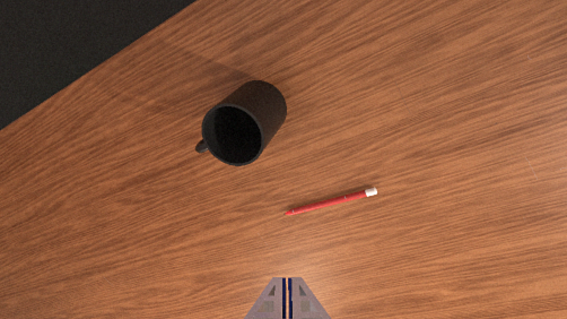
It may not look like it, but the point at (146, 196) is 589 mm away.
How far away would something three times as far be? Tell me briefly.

That would be 1767 mm.

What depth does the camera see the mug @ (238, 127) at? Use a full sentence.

The range from the camera to the mug @ (238, 127) is 474 mm.

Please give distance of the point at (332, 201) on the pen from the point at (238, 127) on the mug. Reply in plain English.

Straight-line distance, the point at (332, 201) on the pen to the point at (238, 127) on the mug: 155 mm.

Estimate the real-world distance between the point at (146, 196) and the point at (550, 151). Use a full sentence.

The segment joining the point at (146, 196) and the point at (550, 151) has a length of 538 mm.

